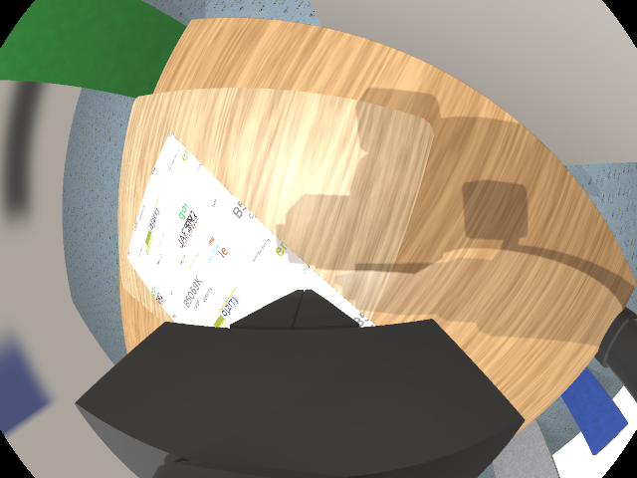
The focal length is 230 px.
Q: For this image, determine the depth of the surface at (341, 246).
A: 18.3 cm.
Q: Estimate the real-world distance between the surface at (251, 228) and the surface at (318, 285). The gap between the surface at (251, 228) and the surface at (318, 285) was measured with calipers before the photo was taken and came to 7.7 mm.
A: That 7.7 mm doesn't fit this picture. I'd estimate 7.7 cm.
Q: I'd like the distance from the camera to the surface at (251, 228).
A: It's about 20.1 cm away.
